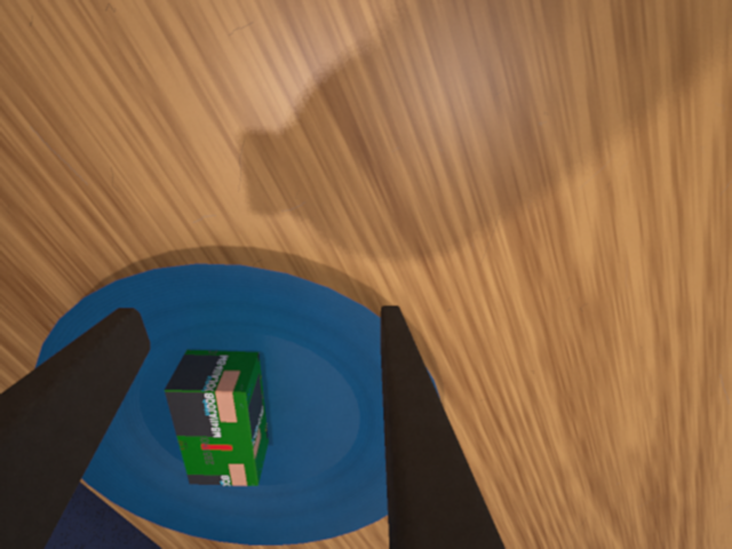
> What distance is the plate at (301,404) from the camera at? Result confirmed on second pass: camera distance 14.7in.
14.7in.
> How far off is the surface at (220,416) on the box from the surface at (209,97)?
It comes to 8.7in.
